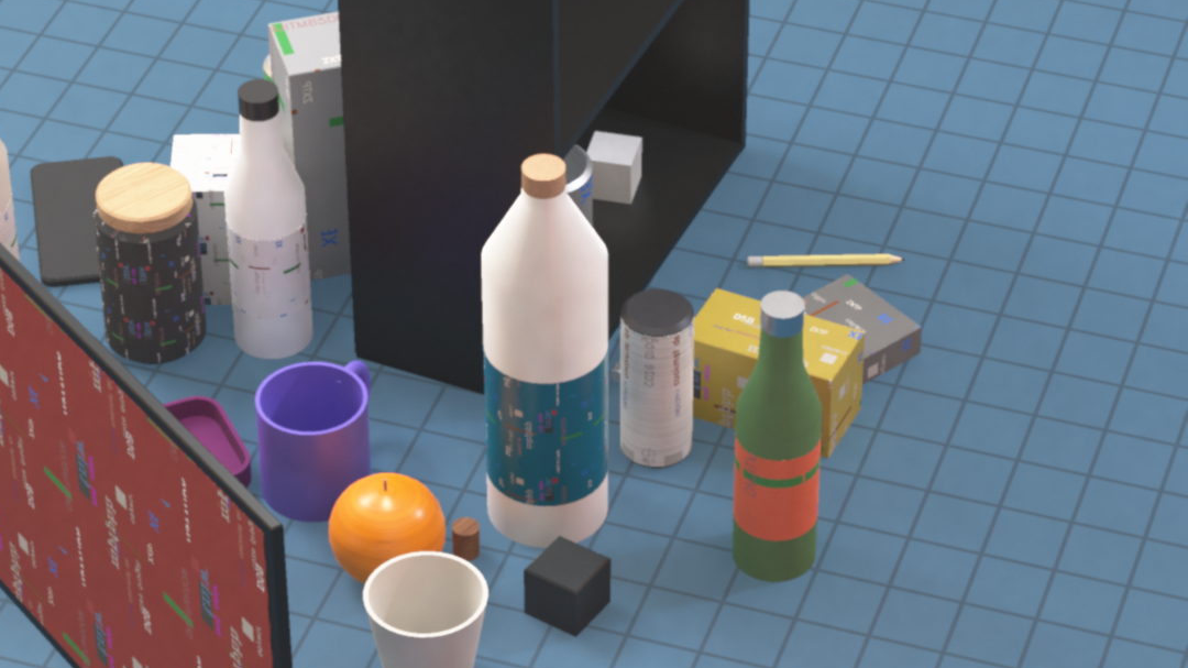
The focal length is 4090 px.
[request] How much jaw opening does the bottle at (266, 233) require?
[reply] In reality, the bottle at (266, 233) is 0.06 m wide.
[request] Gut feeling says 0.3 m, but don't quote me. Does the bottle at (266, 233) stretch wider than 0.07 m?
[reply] No
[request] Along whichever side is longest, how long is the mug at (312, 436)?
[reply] Along its longest axis, the mug at (312, 436) measures 0.12 m.
